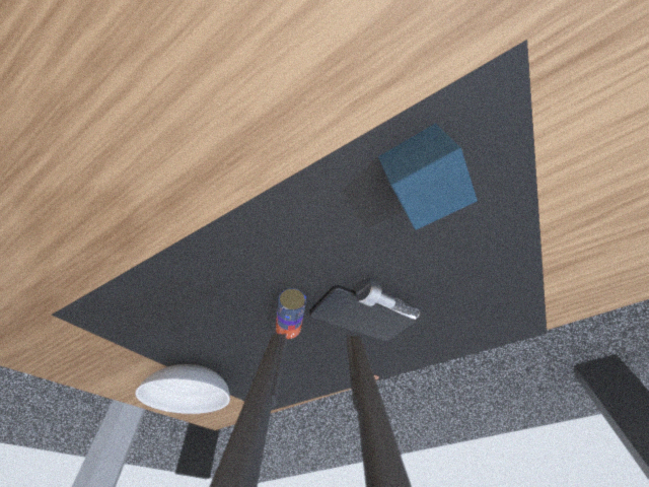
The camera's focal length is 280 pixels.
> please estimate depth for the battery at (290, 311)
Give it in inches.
Approx. 12.5 in.
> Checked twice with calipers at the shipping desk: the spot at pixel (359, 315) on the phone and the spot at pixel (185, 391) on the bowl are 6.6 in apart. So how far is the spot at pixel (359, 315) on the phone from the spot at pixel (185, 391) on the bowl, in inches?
6.6 in.
